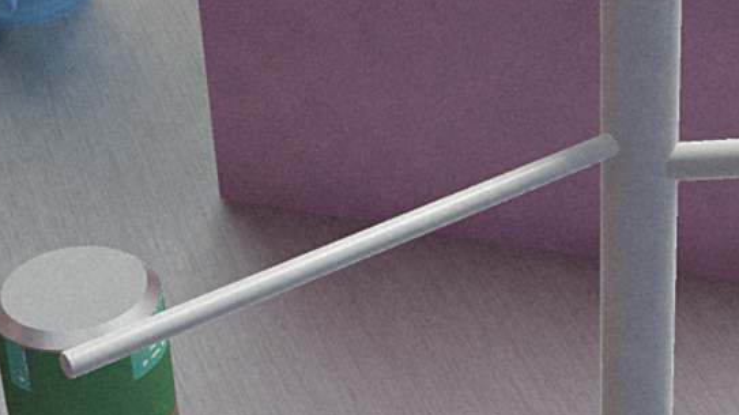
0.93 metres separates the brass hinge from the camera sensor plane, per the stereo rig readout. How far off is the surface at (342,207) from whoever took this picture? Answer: 0.963 metres
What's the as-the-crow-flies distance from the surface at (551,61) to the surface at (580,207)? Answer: 0.068 metres
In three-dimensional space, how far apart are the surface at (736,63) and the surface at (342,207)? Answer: 0.193 metres
